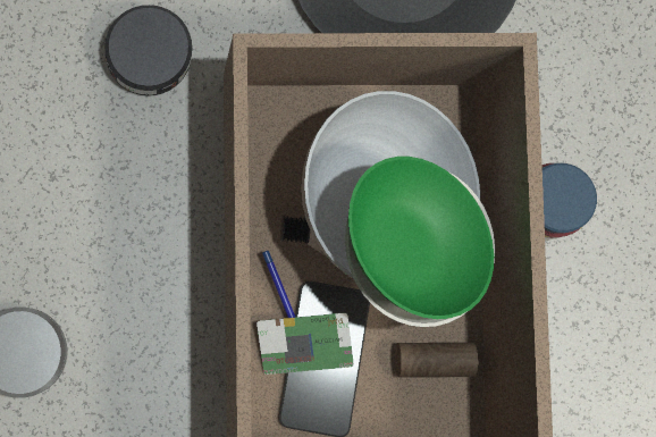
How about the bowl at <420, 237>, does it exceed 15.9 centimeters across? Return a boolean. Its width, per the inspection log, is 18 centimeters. True
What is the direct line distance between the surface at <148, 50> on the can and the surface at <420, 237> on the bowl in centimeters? 39.8
